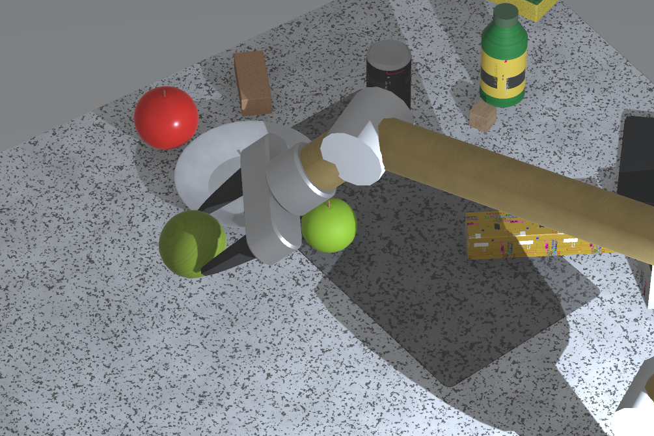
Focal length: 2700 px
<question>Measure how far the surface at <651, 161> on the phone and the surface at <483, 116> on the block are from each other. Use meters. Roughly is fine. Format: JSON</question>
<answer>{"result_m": 0.2}</answer>
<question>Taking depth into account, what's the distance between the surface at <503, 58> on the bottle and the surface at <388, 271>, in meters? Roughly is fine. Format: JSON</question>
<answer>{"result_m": 0.3}</answer>
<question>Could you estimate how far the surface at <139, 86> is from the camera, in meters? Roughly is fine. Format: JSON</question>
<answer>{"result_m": 4.4}</answer>
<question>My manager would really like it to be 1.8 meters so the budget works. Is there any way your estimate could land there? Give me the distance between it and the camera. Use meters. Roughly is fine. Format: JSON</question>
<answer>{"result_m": 4.4}</answer>
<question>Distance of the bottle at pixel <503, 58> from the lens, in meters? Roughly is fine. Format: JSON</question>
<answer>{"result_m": 3.2}</answer>
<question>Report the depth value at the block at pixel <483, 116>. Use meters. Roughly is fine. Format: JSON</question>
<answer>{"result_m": 3.3}</answer>
